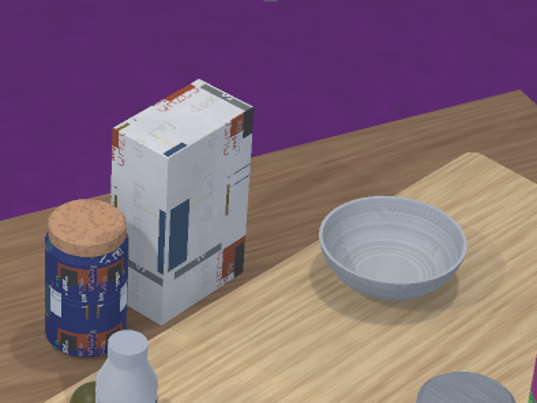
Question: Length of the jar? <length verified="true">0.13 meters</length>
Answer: 0.13 meters

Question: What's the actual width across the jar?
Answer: 0.07 meters

